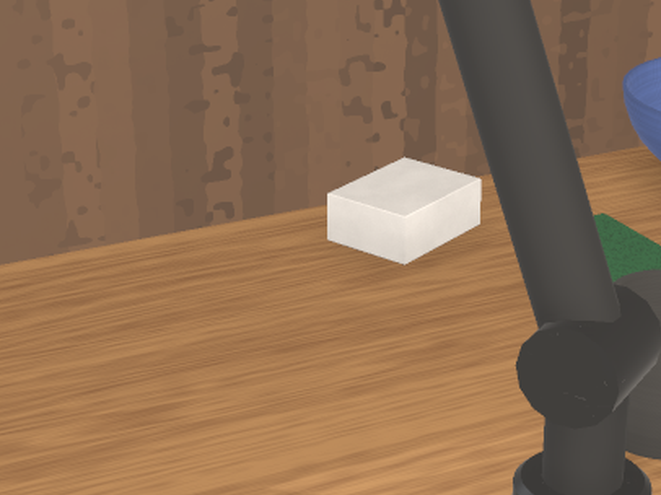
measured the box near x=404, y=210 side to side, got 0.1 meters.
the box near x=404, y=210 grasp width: 0.1 meters.
